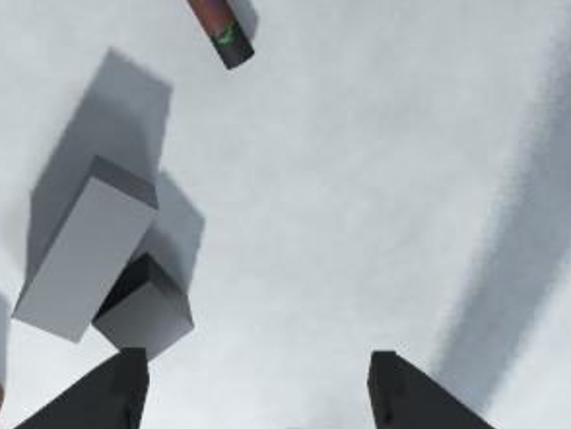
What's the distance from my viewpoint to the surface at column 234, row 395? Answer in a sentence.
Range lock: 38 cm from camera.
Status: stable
Relative to the camera, the surface at column 234, row 395 sits at a depth of 38 cm.
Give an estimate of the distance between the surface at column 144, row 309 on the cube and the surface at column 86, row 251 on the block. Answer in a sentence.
The 3D distance between the surface at column 144, row 309 on the cube and the surface at column 86, row 251 on the block comes to 4.6 cm.
